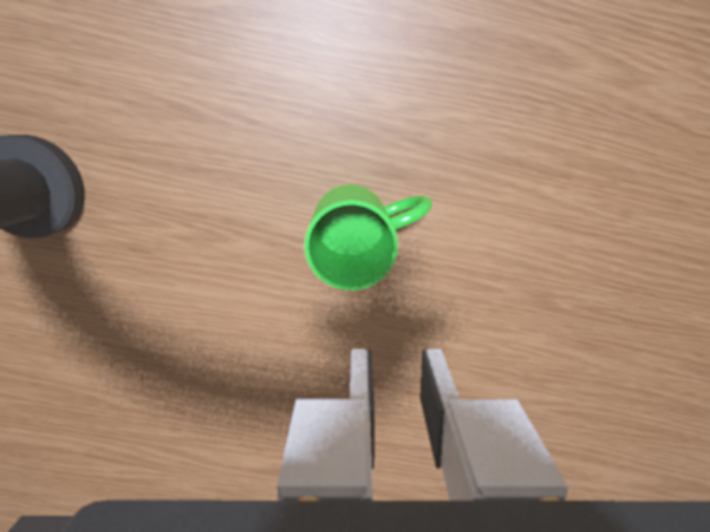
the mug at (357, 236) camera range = 412 millimeters
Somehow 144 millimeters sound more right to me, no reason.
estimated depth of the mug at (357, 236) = 412 millimeters
